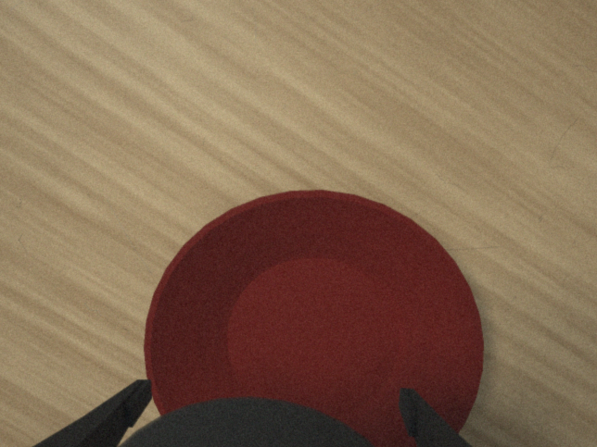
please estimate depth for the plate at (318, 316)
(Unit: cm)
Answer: 19
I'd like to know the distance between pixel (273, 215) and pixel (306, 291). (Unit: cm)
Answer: 4.3
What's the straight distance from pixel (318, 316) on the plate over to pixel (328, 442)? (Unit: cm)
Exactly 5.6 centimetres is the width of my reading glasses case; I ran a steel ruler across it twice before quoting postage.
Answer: 12.3
